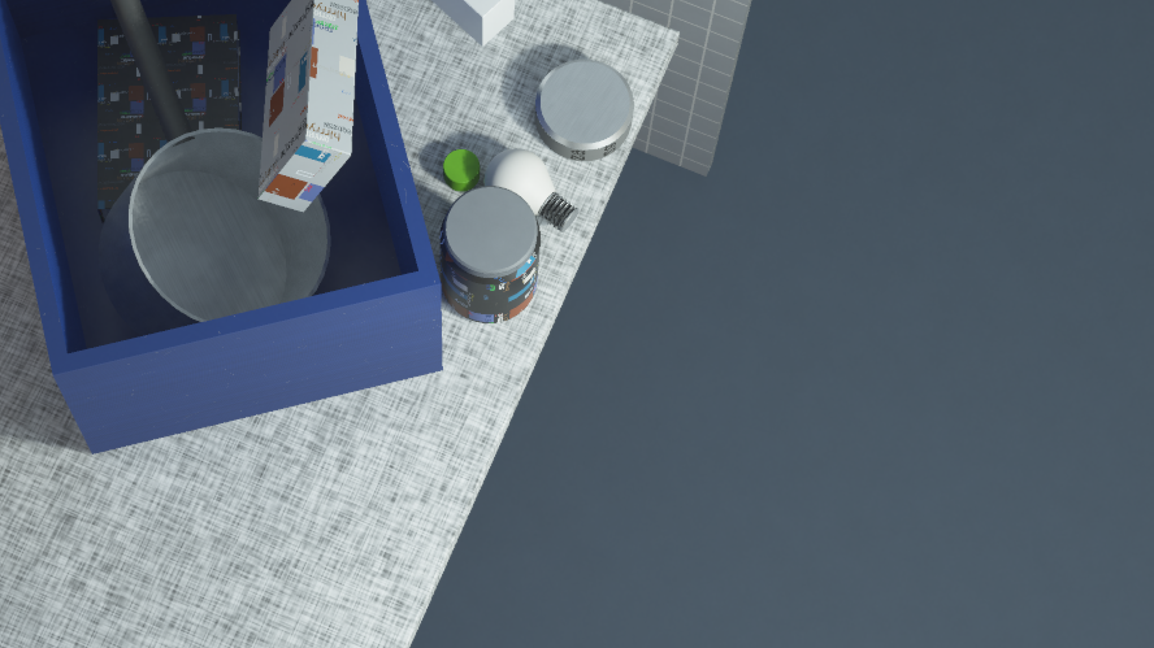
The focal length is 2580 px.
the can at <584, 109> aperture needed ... 0.08 meters
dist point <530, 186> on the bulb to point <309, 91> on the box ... 0.28 meters
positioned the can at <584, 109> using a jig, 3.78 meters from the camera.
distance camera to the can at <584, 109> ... 3.78 meters
